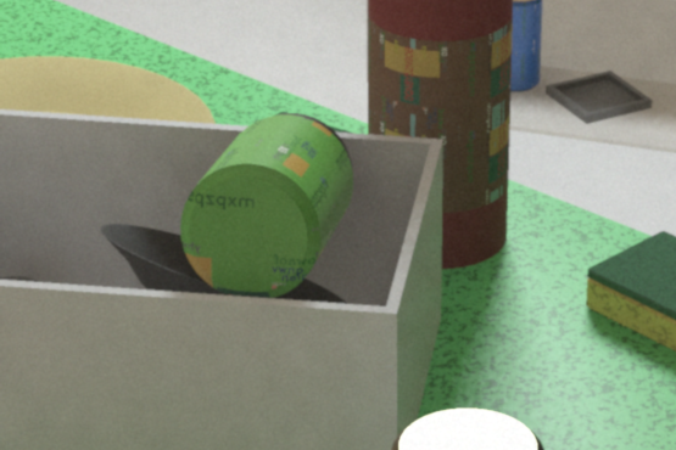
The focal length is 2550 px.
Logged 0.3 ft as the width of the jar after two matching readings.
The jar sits 5.6 ft from the camera.
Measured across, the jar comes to 0.3 ft.
